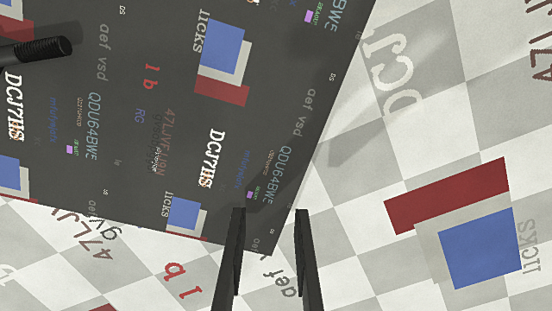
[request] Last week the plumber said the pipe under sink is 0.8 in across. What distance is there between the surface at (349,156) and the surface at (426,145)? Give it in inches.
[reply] 1.8
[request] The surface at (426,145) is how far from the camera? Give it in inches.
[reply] 7.4
